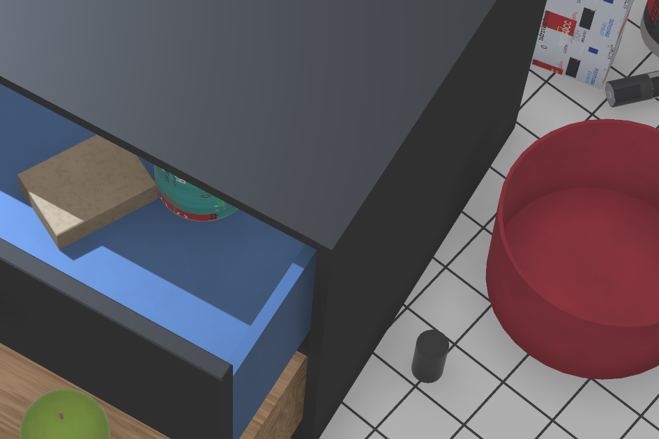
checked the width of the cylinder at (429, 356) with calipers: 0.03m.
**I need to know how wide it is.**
0.03m.

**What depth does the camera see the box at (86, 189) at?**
1.64m.

